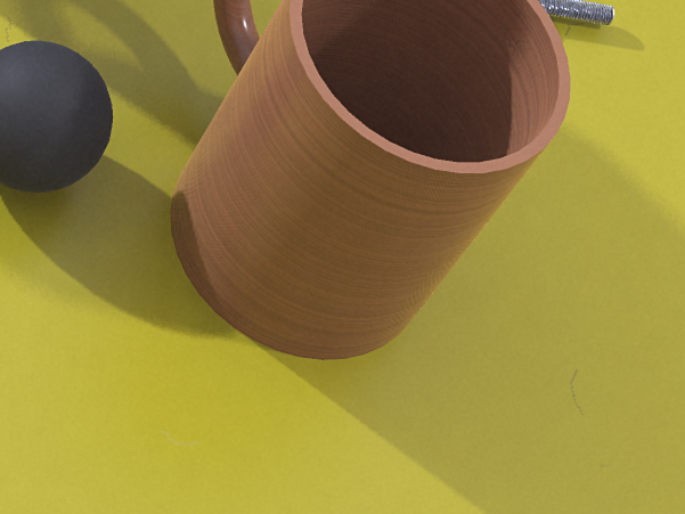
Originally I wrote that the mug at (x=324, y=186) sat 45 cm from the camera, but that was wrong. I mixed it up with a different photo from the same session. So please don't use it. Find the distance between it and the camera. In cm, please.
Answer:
63.5 cm.
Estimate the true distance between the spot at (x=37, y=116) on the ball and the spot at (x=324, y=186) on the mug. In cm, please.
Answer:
7.5 cm.
